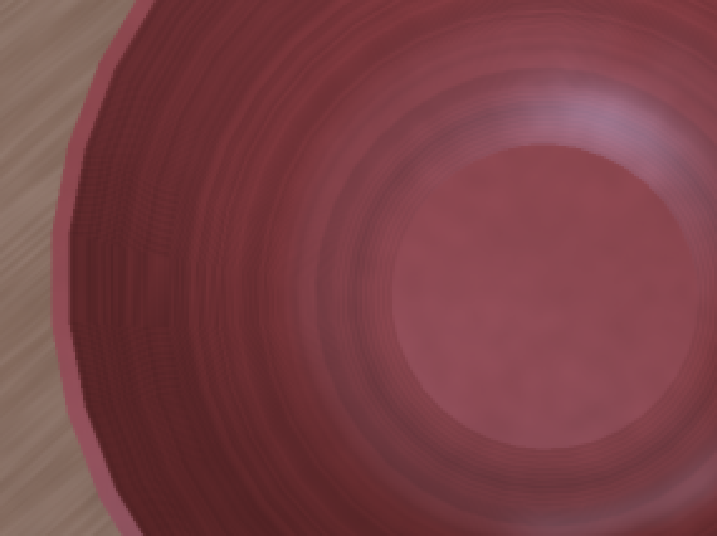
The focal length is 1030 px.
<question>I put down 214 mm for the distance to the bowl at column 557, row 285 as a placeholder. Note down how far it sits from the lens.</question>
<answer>242 mm</answer>
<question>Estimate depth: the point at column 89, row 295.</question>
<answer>194 mm</answer>
